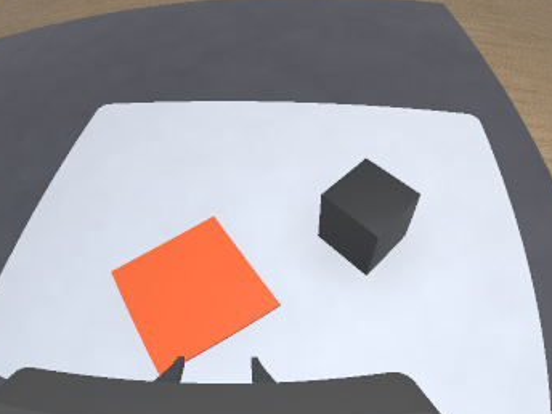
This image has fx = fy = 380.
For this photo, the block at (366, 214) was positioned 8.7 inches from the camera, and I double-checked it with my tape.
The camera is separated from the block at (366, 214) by 8.7 inches.
